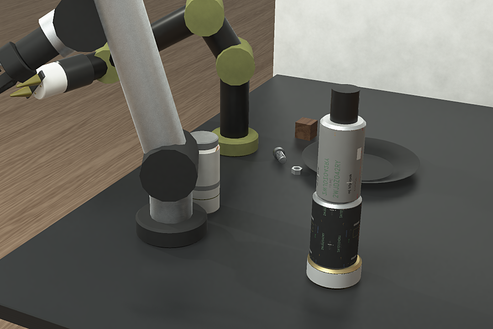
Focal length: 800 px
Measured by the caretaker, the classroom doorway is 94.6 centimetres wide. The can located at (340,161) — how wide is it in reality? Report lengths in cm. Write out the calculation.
Distance from the camera ≈ 116.7 cm
Opposite edges: (318, 157), (363, 161)
Size in the image = √((363 - 318)² + (161 - 157)²) = 45 px
True size = distance from the camera × size in the image / focal length = 116.7 × 45 / 800 = 6.6 cm
